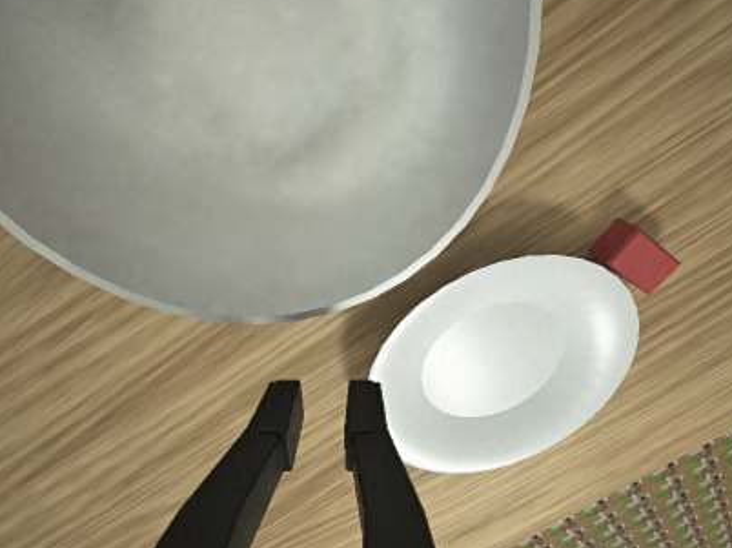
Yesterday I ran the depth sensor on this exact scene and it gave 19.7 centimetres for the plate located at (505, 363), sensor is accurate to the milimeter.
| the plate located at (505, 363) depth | 19.7 centimetres |
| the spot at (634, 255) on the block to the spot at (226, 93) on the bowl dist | 17.8 centimetres |
